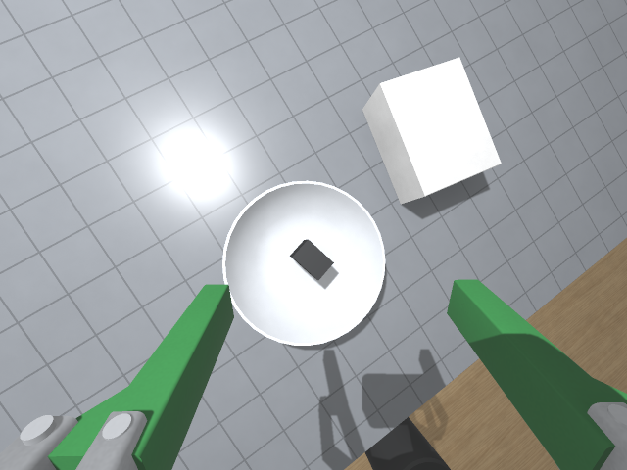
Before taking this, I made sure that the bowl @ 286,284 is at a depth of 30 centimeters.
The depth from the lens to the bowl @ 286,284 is 30 centimeters.
